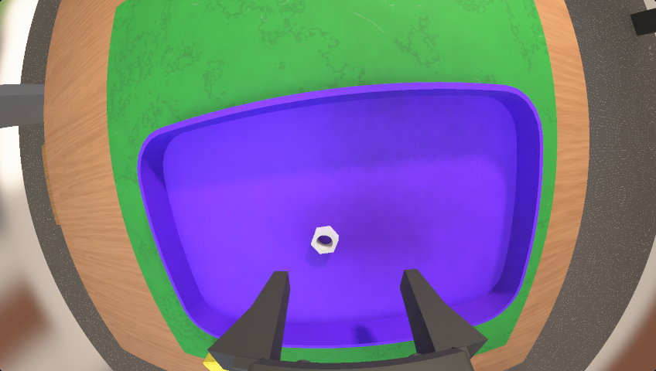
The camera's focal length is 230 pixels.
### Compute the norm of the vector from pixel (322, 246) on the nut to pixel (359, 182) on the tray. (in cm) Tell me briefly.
Just about 5 centimetres.

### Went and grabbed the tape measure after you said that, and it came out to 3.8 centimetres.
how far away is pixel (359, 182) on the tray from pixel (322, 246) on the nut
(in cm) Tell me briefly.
Straight line: 3.8 centimetres.

